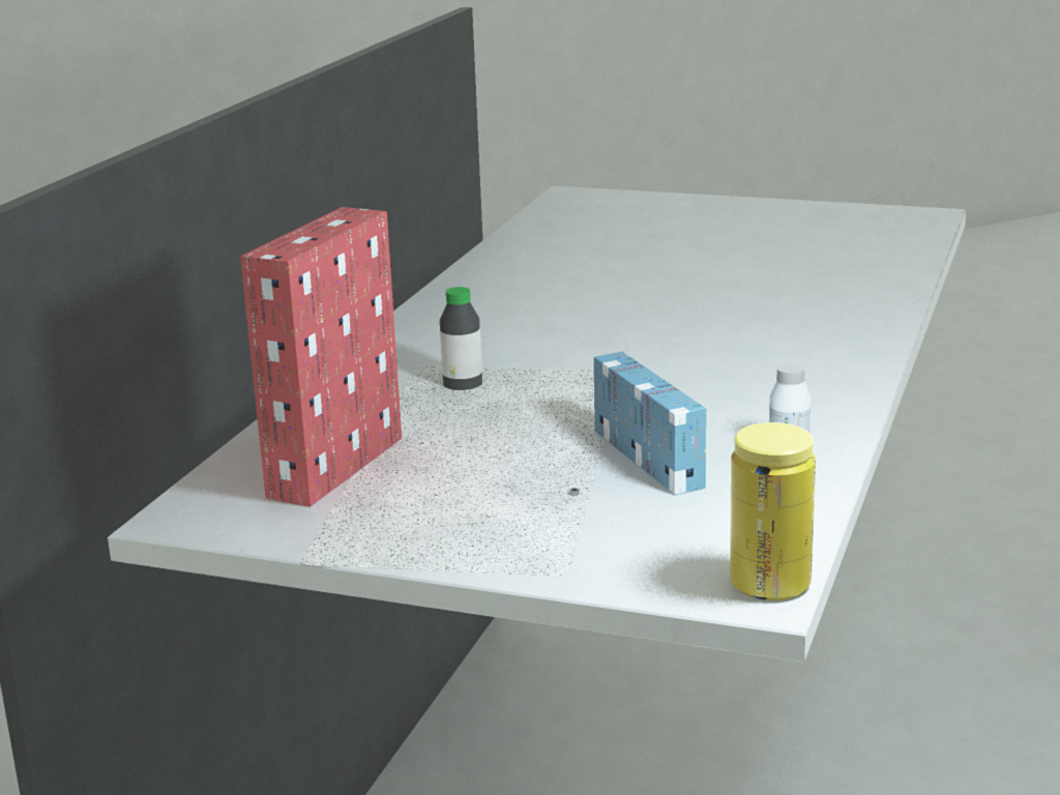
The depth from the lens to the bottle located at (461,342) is 2 m.
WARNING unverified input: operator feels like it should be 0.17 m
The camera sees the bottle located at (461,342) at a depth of 2 m.
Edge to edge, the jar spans 0.07 m.
